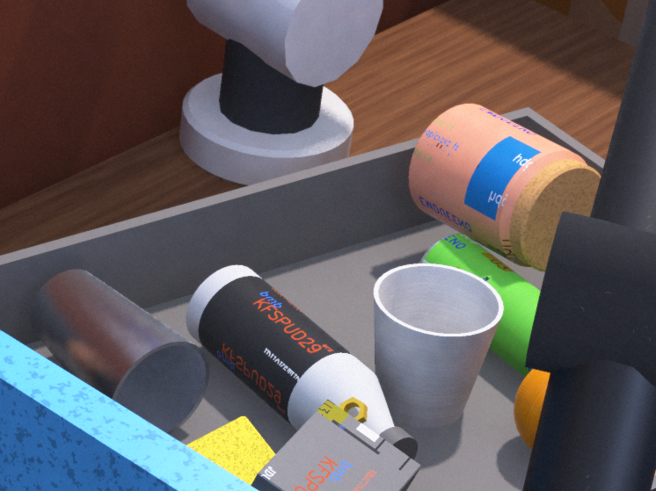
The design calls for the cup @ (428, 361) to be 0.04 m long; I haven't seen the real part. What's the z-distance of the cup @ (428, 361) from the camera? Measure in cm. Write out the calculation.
True size ≈ 11.0 cm
Opposite edges: (438, 264), (438, 427)
Apparent size = 427 - 264 = 163 px
Focal length ≈ 2520 px
Depth = focal length * true size / apparent size = 2520 * 11.0 / 163 = 170.1 cm
